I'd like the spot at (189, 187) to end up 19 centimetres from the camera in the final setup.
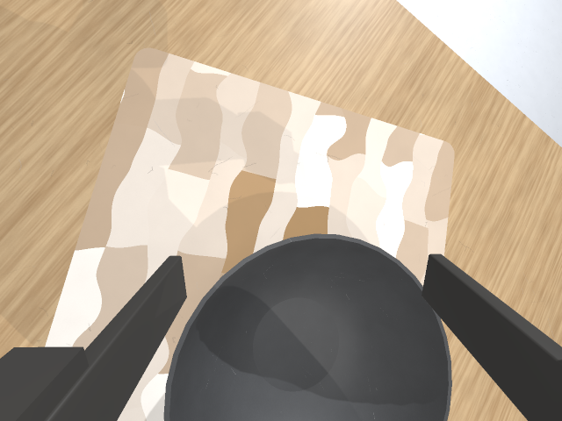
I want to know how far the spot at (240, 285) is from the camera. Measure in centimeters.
about 19.4 centimetres

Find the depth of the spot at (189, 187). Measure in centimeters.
about 22.6 centimetres

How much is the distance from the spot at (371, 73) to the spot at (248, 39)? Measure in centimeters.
about 13.2 centimetres

